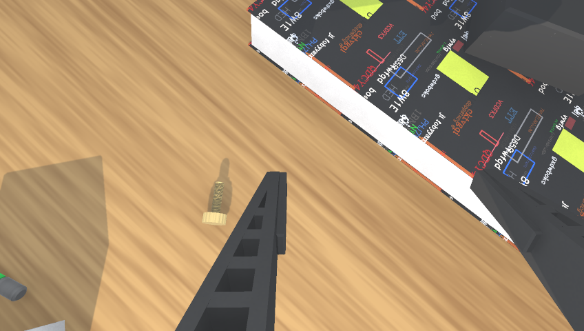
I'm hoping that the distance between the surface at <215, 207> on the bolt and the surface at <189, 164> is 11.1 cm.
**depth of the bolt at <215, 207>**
Roughly 15.8 cm.

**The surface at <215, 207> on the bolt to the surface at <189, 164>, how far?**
About 3.2 cm.

